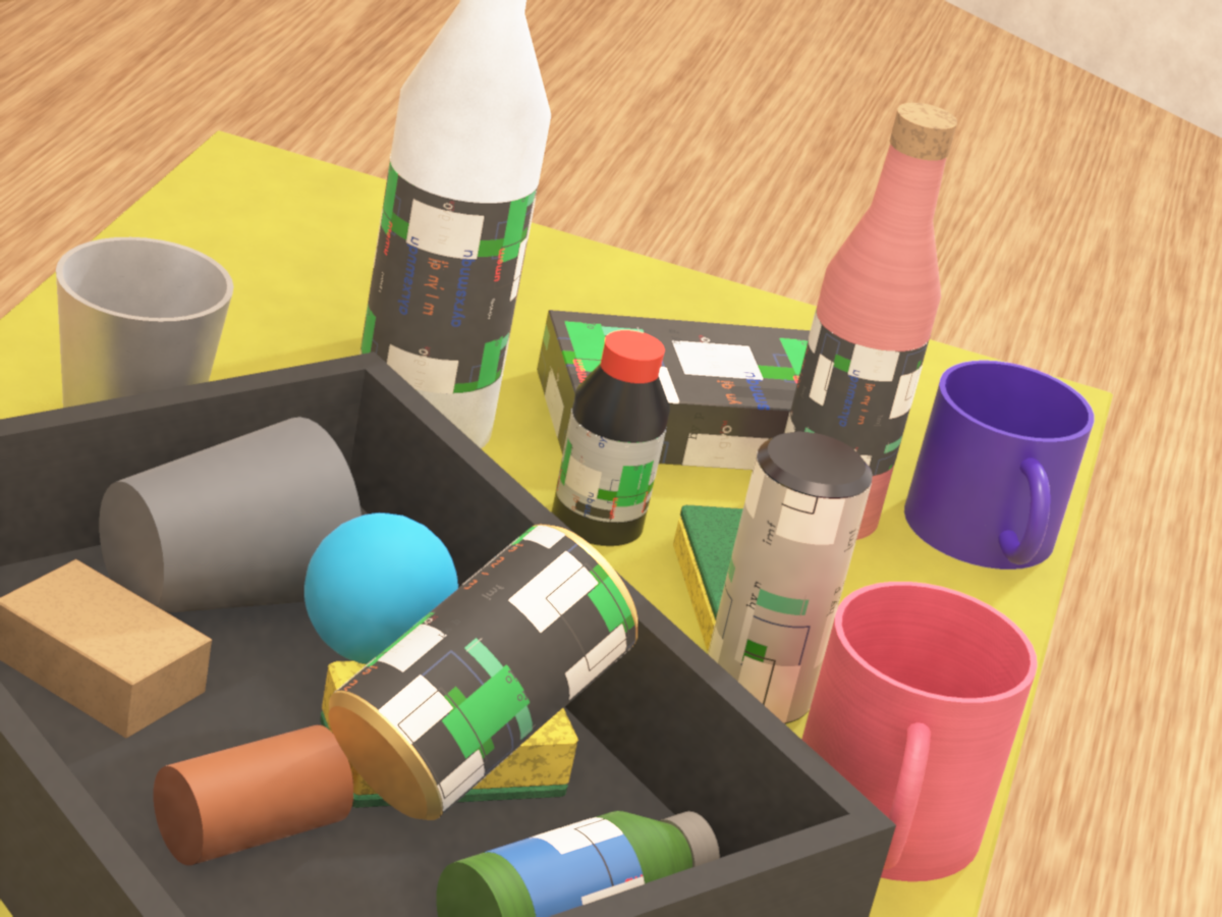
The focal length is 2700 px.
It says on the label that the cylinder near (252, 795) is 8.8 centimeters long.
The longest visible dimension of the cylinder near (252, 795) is 8.8 centimeters.
